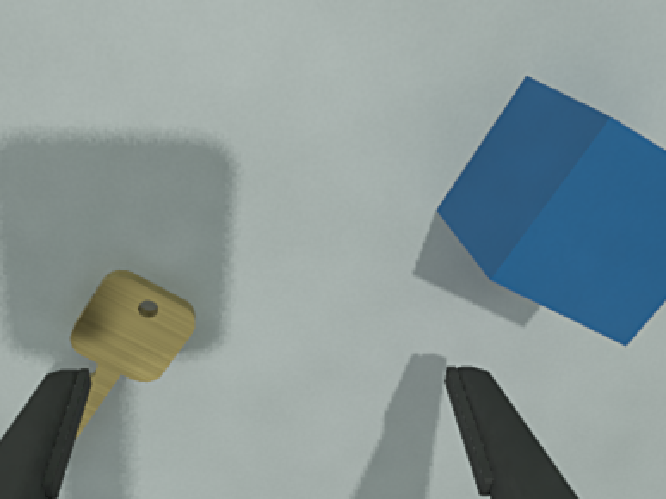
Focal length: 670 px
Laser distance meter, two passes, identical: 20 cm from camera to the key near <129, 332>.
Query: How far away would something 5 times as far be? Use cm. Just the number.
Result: 100
